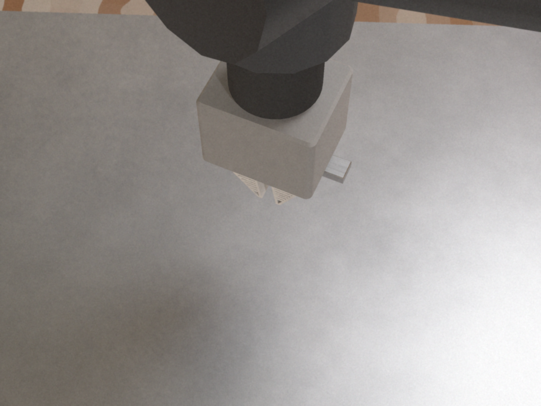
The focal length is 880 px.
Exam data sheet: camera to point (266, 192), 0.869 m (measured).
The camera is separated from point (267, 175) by 0.646 m.
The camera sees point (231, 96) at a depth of 0.61 m.
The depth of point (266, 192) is 0.869 m.
